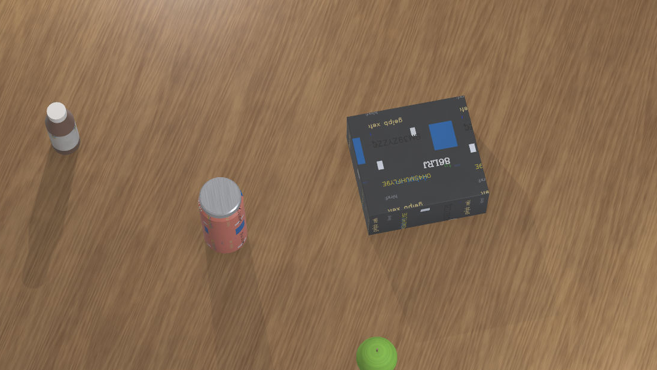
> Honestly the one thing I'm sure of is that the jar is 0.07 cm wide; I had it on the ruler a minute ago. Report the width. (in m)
That 0.07 cm doesn't fit this picture. I'd estimate 0.07 m.
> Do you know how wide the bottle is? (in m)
0.05 m
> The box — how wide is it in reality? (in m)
0.2 m
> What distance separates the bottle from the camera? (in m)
2.98 m
